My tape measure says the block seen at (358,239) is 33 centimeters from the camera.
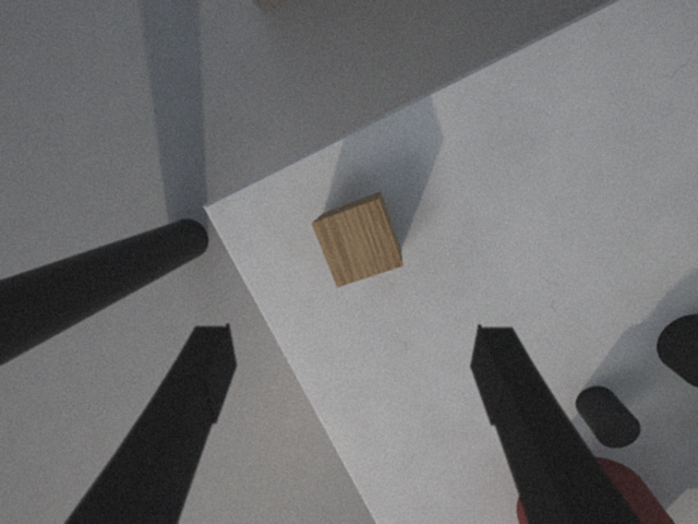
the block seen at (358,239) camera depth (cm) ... 33
